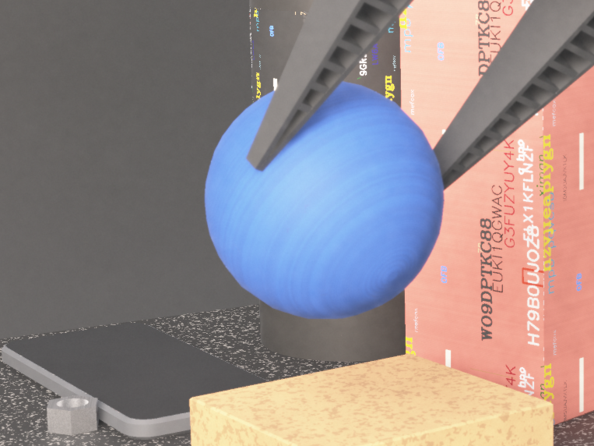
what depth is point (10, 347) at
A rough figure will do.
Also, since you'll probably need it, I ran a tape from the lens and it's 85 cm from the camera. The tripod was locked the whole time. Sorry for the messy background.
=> The answer is 85 cm.
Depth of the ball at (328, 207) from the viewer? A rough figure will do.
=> Depth: 49 cm.
